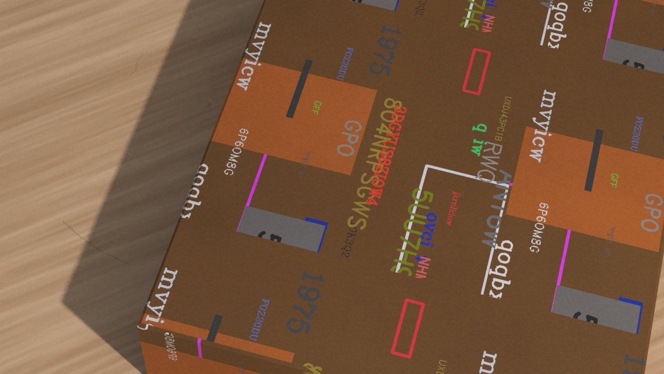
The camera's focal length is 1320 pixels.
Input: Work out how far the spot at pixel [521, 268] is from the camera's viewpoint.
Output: 34.2 cm
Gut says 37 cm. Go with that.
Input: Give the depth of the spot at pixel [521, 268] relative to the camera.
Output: 34.2 cm
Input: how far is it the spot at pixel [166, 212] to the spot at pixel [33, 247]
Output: 3.9 cm
